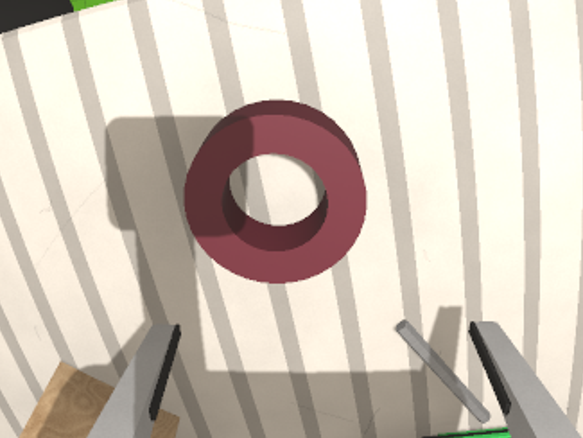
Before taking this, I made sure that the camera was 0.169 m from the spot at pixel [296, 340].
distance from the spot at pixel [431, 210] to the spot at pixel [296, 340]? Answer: Roughly 0.056 m
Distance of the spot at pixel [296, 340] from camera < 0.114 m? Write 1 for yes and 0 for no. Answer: 0
